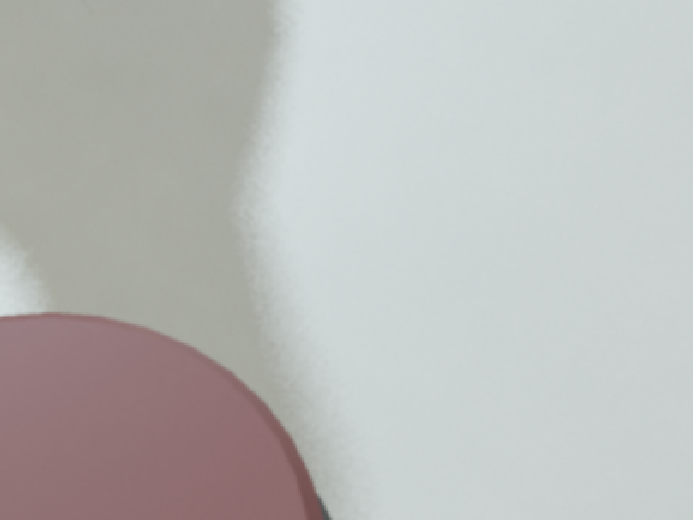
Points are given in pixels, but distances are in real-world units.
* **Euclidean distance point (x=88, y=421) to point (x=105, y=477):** 0.3 inches
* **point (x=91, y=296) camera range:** 26.9 inches
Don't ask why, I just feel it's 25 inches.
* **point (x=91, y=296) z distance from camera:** 26.9 inches
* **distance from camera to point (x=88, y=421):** 20.9 inches
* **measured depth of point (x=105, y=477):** 20.7 inches
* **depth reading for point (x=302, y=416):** 26.4 inches
